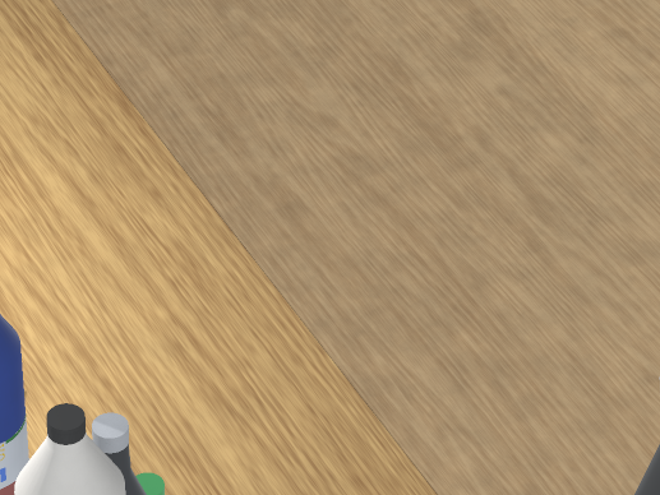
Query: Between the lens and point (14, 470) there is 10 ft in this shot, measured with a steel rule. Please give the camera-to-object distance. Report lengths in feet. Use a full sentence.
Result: The z-distance from the camera to point (14, 470) is 10 ft.
